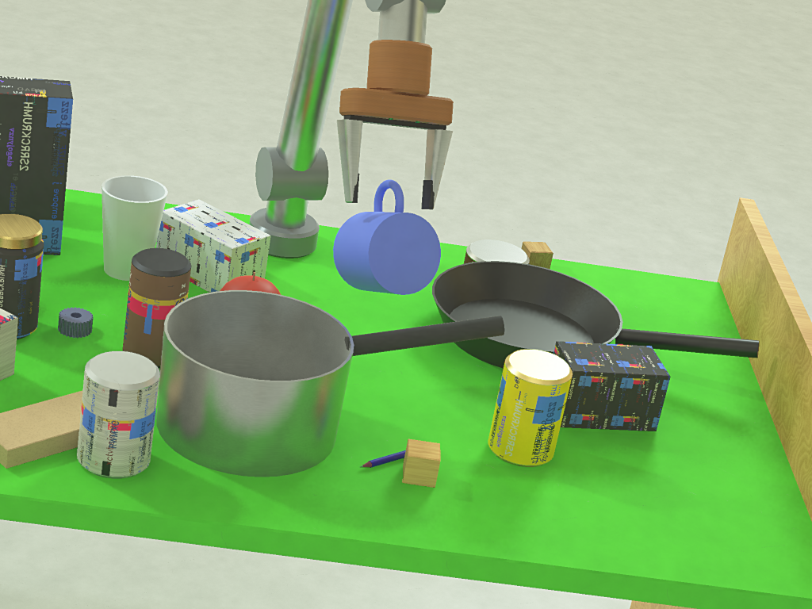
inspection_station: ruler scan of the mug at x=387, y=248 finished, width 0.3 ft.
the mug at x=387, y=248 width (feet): 0.3
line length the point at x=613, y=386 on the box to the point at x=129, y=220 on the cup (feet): 1.6
